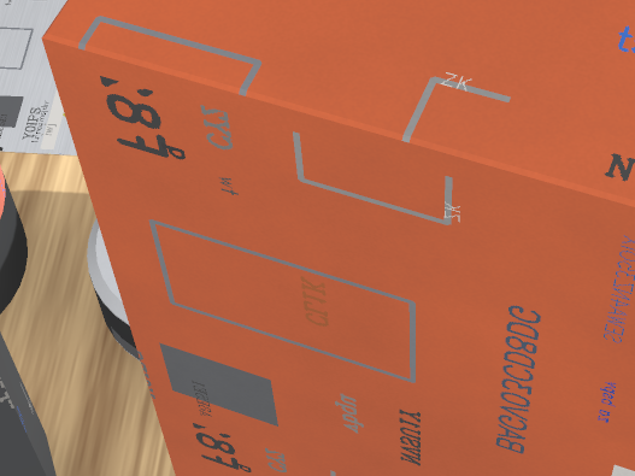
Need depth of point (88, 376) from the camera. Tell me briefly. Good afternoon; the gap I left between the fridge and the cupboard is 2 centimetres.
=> Approximately 56.7 centimetres.
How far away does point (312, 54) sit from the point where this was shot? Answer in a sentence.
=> I'd say 27.6 centimetres.
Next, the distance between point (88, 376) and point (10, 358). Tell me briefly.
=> approx 7 centimetres
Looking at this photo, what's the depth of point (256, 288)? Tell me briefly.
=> Roughly 32.9 centimetres.
